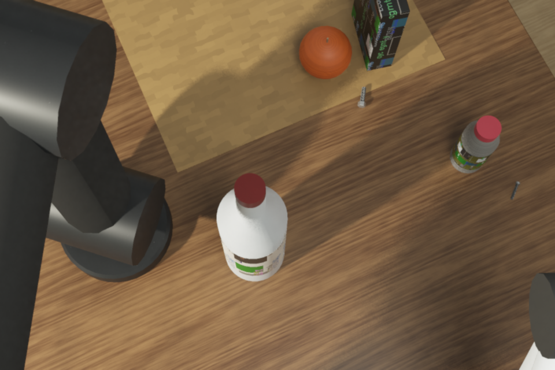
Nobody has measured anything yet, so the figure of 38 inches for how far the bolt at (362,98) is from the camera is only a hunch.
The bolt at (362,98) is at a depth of 44.4 inches.
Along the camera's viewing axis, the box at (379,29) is 40.4 inches out.
